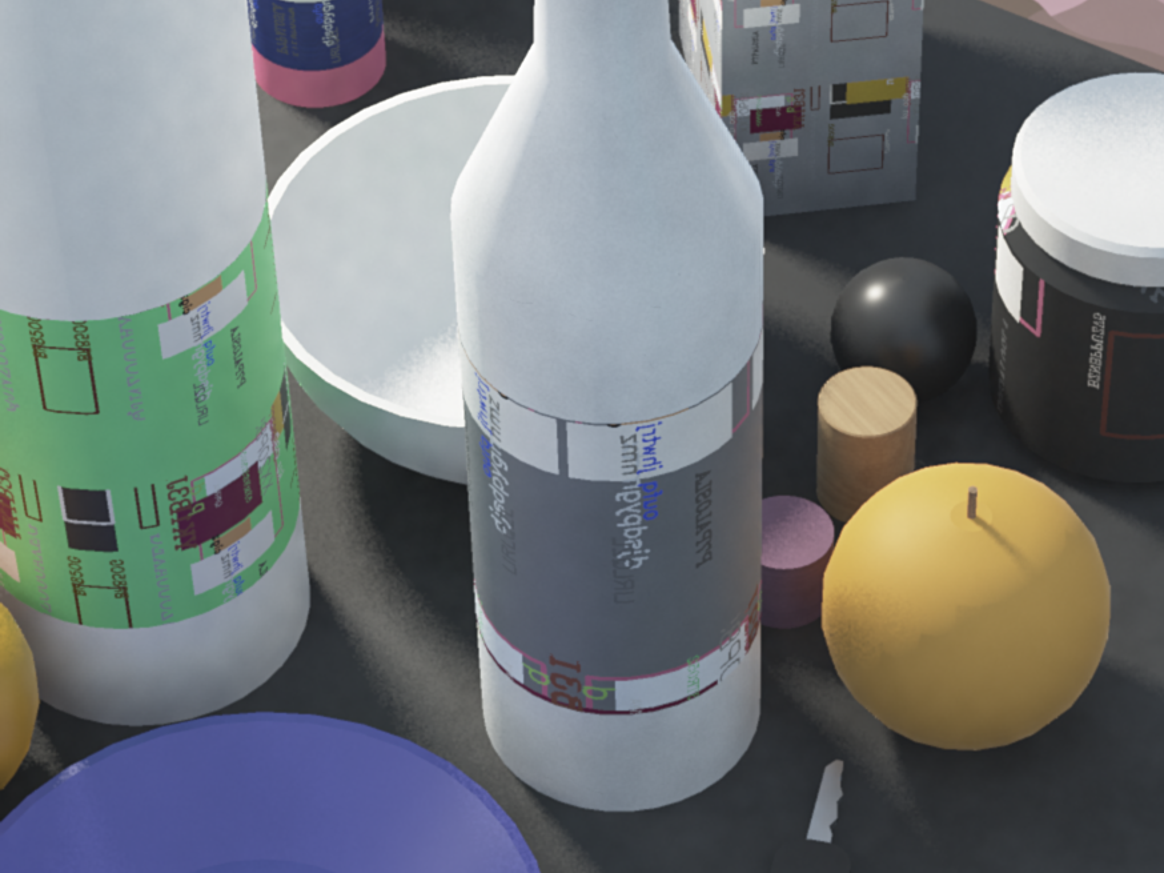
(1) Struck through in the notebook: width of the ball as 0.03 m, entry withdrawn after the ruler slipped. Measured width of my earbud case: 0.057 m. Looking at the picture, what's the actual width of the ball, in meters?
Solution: Just about 0.041 m.
